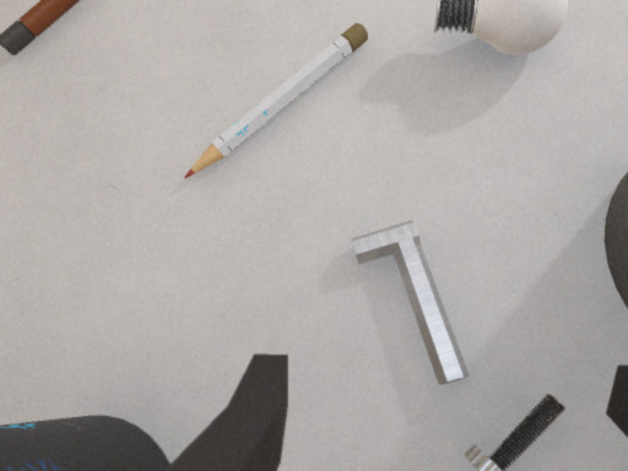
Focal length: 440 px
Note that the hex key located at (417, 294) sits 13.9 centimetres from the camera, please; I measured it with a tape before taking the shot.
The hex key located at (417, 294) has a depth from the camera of 13.9 centimetres.
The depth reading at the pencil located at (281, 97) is 17.2 centimetres.
